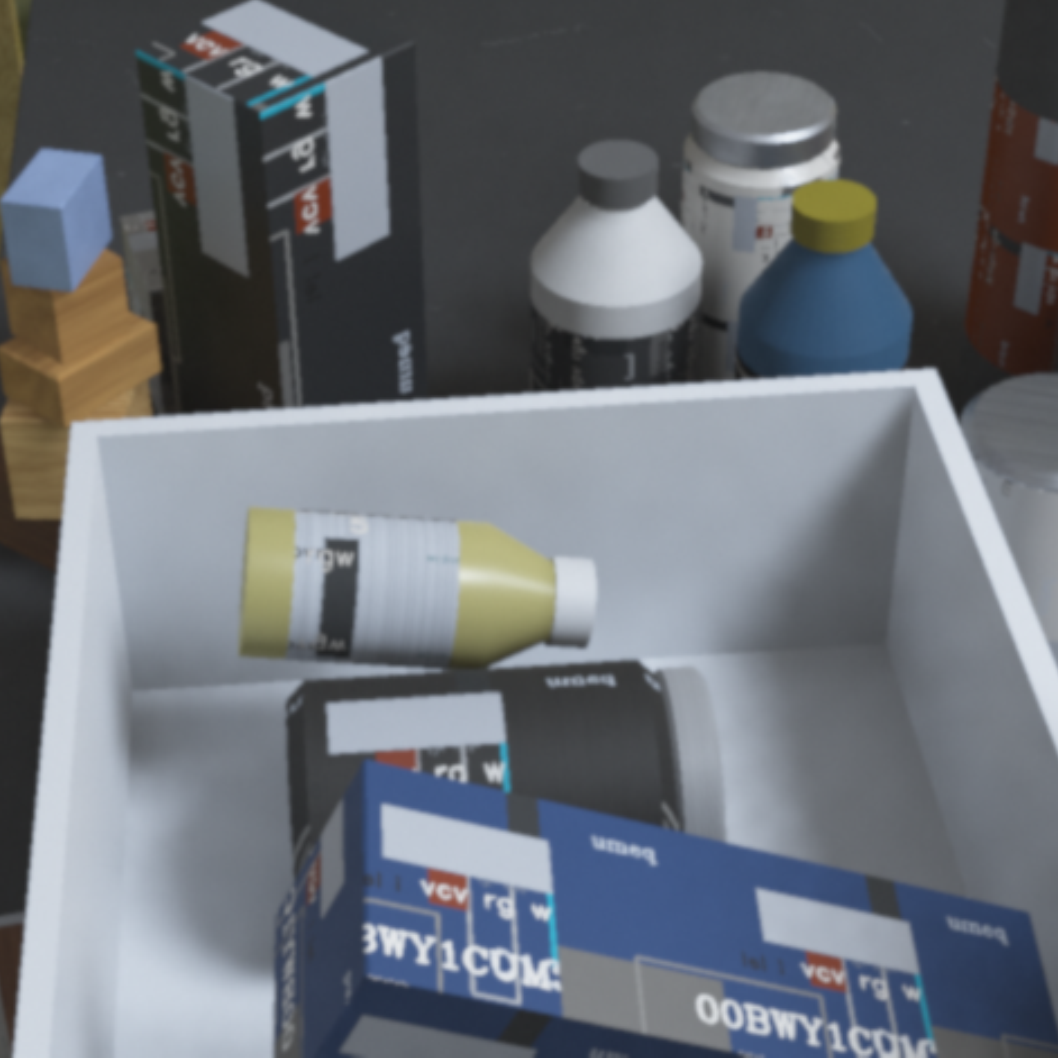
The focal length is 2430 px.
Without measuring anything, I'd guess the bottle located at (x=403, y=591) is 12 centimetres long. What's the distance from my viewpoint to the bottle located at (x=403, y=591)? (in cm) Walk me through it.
Physical size ≈ 11.6 cm
Endpoints: (241, 581), (593, 603)
Size in pixels = √((593 − 241)² + (603 − 581)²) = 353 px
Distance = focal length × physical size / size in pixels = 2430 × 11.6 / 353 = 79.9 cm
